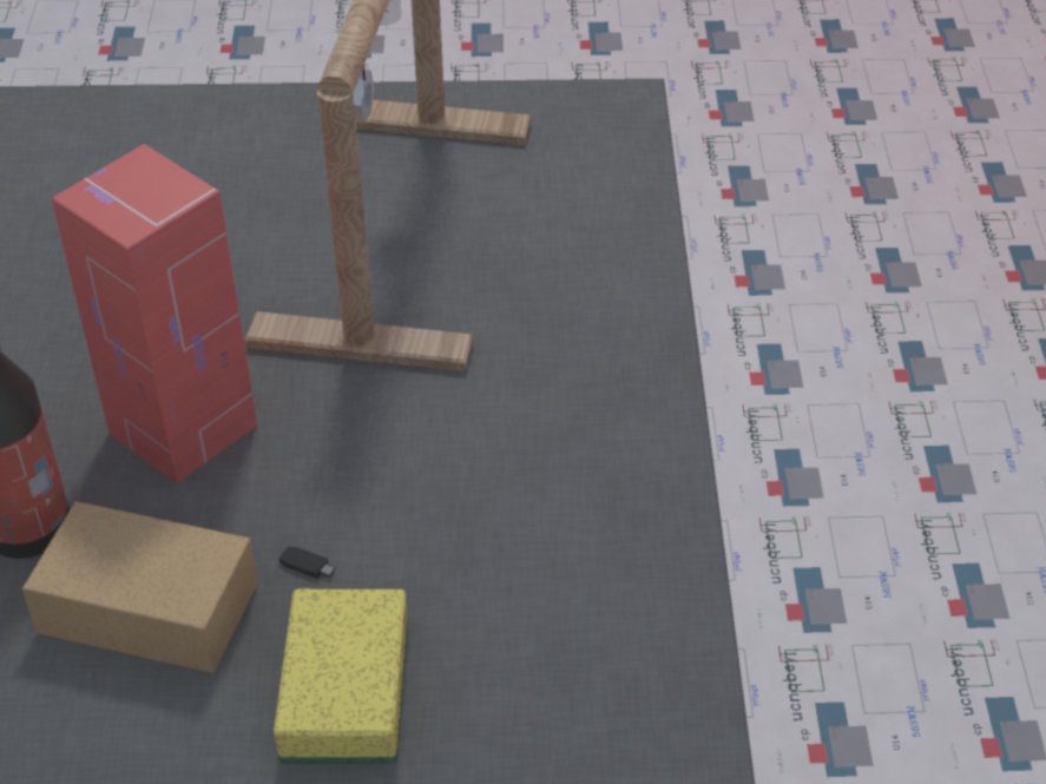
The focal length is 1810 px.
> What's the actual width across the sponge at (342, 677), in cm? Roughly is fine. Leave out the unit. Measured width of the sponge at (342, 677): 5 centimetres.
5
